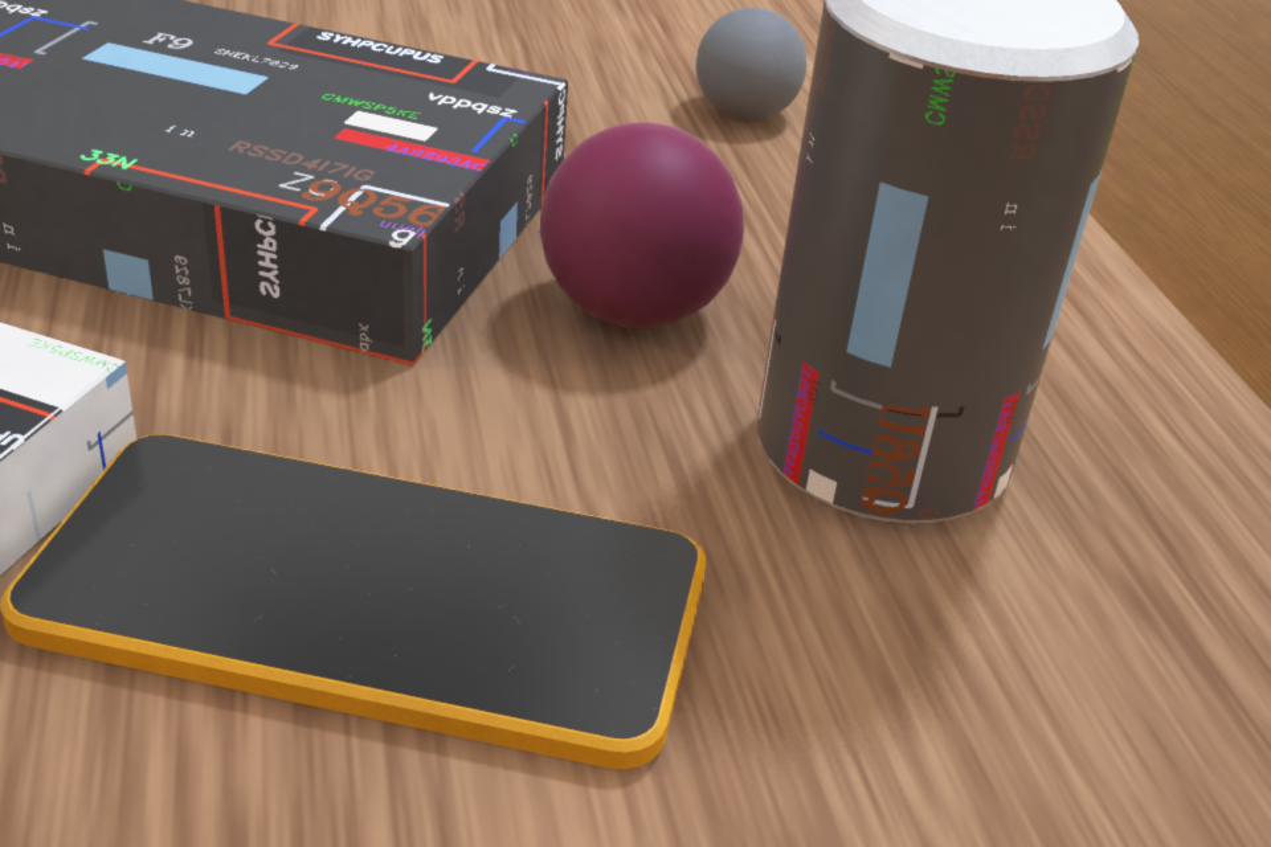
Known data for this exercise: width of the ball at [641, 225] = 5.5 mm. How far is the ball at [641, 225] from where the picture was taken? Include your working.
5.5 mm can't be right, so I'll go by the picture.
Actual size ≈ 5.5 cm
Endpoints: (540, 224), (743, 224)
Apparent size = 743 - 540 = 203 px
Focal length ≈ 1480 px
Distance = focal length · actual size / apparent size = 1480 · 5.5 / 203 = 40.1 cm
